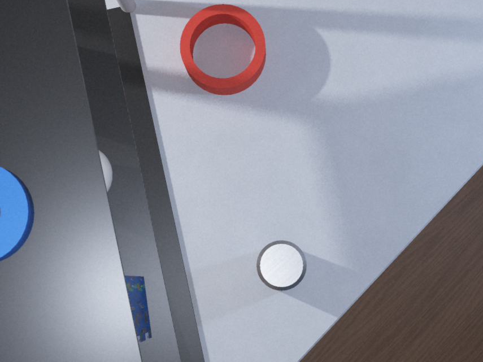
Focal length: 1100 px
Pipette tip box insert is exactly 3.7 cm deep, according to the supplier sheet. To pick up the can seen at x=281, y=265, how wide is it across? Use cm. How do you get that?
Distance ≈ 115.7 cm
Endpoints: (263, 247), (299, 282)
Span in pixels = √((299 − 263)² + (282 − 247)²) = 50 px
Physical span = distance × span in pixels / focal length = 115.7 × 50 / 1100 = 5.3 cm
